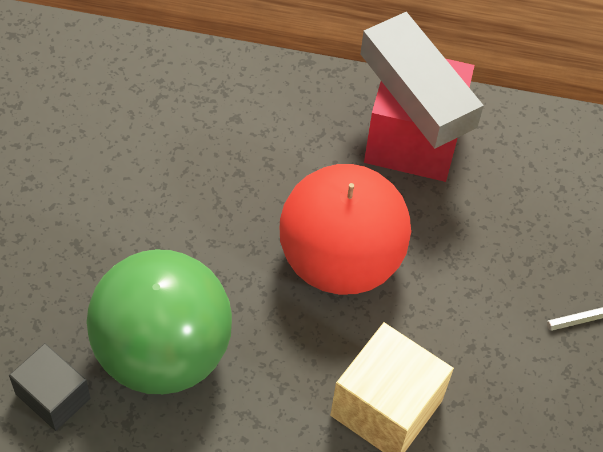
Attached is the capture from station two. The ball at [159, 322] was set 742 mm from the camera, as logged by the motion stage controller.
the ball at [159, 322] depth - 742 mm
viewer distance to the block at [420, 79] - 843 mm
